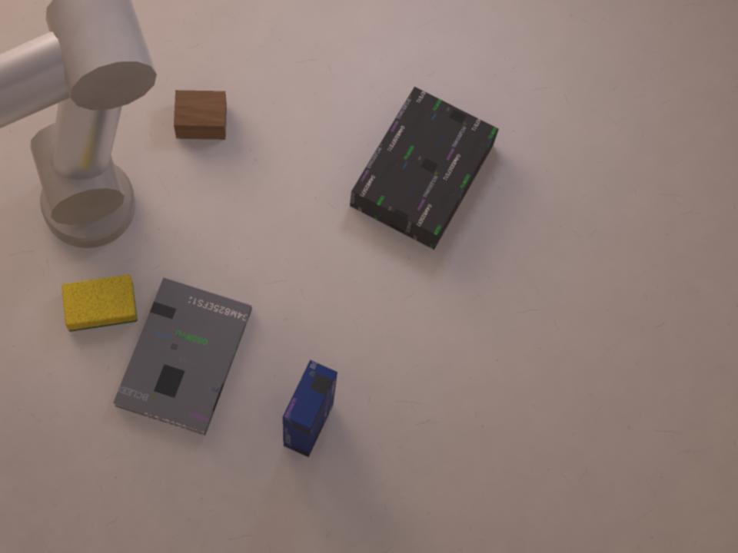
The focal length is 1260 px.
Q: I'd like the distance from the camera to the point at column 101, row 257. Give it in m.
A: 1.94
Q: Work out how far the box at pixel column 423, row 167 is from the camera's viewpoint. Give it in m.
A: 1.96
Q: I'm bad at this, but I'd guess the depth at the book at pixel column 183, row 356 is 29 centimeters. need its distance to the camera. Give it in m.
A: 1.87
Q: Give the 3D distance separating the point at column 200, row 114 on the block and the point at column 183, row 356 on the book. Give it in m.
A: 0.39
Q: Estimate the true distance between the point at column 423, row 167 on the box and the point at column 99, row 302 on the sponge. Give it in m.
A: 0.54
